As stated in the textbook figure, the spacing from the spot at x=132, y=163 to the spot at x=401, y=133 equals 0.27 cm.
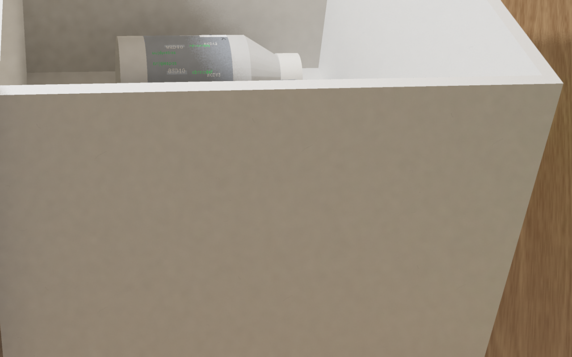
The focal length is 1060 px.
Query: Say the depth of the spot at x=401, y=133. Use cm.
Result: 37.6 cm.
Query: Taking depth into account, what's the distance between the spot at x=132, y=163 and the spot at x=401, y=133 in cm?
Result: It looks closer to 9.5 cm, so I'd double-check that 0.27 cm.
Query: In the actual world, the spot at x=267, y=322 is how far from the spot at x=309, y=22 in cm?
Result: 30.7 cm.
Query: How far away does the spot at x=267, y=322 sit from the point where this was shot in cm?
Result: 42 cm.
